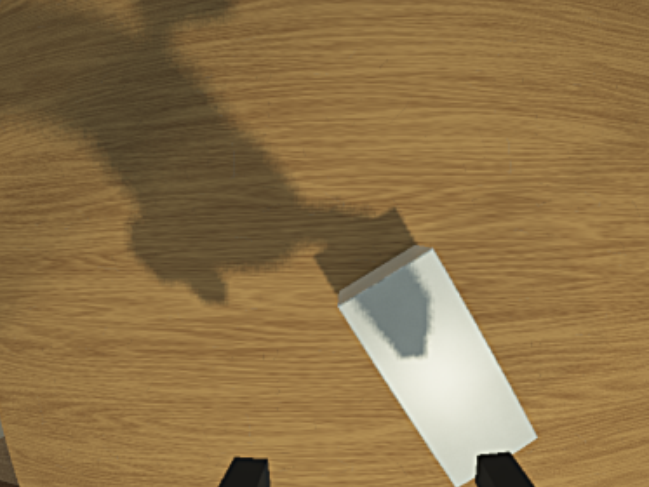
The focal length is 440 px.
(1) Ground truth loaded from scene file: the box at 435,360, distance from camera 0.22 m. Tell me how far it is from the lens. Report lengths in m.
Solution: 0.22 m.
